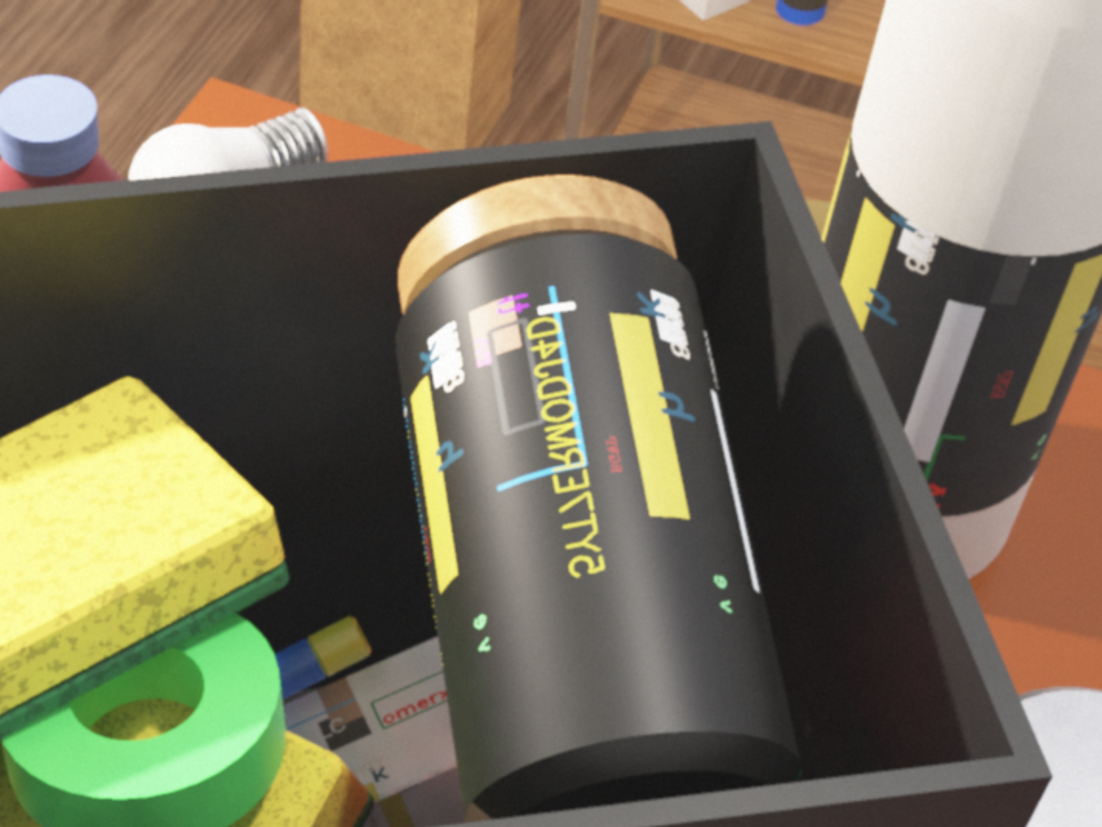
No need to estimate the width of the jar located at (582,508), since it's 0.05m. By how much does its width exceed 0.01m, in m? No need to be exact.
0.04m

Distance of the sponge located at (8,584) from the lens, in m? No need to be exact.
0.36m

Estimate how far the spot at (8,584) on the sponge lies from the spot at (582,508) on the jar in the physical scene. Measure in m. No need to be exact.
0.1m

